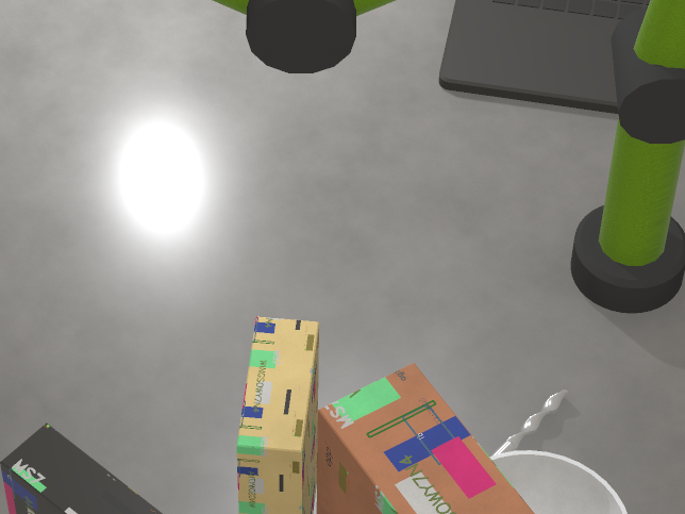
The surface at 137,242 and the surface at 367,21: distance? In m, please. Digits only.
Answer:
0.27
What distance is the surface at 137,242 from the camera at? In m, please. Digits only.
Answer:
1.6
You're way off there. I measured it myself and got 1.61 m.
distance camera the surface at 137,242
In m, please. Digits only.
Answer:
1.61
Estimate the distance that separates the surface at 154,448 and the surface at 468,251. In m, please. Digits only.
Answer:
0.27
